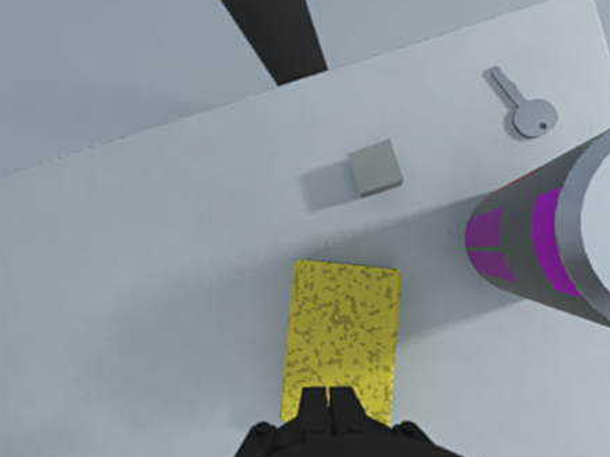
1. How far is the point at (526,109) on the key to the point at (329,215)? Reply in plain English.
It's about 13.4 centimetres.
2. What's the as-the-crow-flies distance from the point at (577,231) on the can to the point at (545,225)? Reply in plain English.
It comes to 1.1 centimetres.
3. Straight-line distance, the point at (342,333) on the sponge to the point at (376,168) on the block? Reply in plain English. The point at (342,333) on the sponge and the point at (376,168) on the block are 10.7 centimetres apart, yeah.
You said it's 10.7 centimetres.
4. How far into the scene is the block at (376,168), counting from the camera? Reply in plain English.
Depth: 21.4 centimetres.
